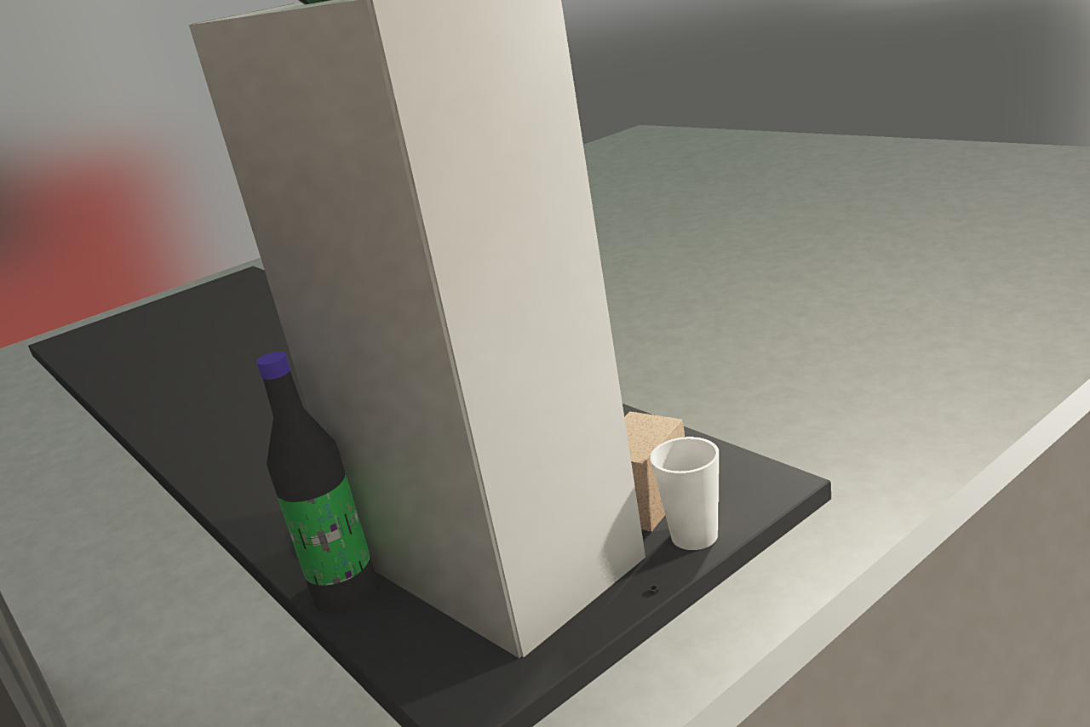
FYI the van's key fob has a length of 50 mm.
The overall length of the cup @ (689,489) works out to 123 mm.
